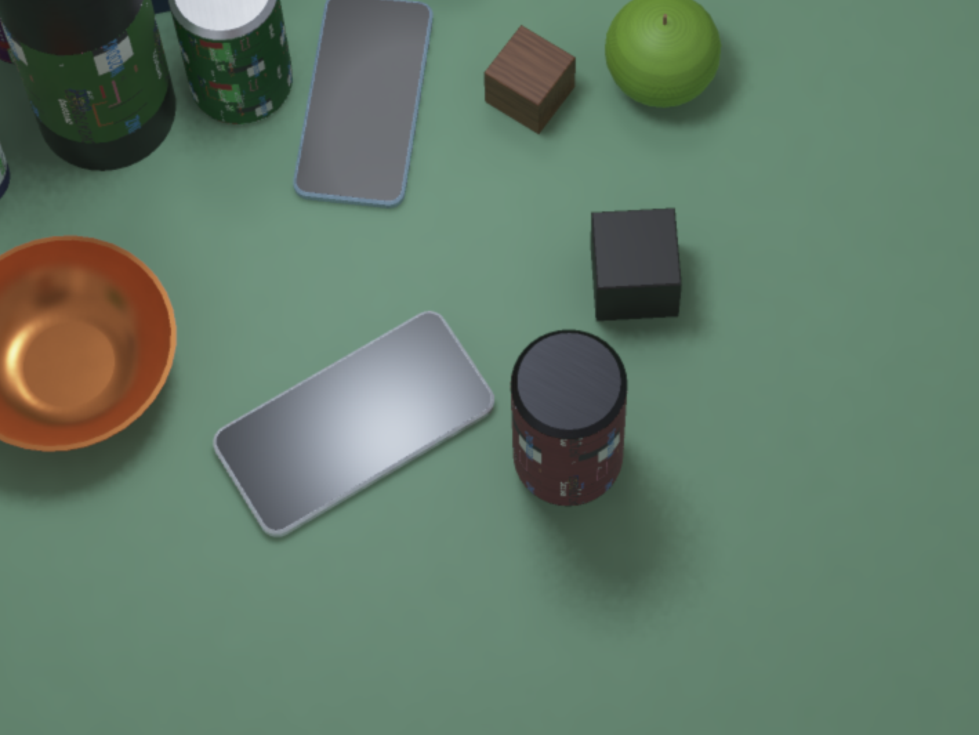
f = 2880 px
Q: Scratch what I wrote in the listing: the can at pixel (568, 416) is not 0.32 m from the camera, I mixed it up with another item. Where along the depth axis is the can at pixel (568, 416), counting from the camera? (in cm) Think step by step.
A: True size ≈ 6.3 cm
Edge pixels: (511, 417), (624, 417)
Size in pixels = 624 − 511 = 113 px
Depth = focal length × true size ÷ size in pixels = 2880 × 6.3 ÷ 113 = 160.6 cm
